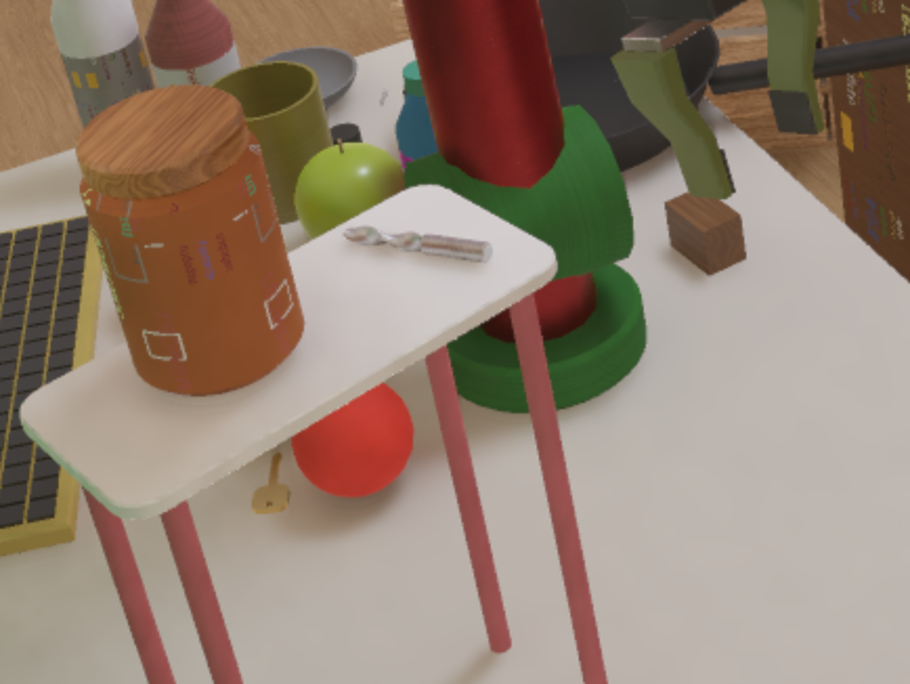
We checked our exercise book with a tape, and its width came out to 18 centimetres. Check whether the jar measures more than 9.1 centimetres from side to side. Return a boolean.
false
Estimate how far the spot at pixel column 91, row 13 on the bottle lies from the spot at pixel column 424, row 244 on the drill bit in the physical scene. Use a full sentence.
From the spot at pixel column 424, row 244 on the drill bit to the spot at pixel column 91, row 13 on the bottle it is 67 centimetres.
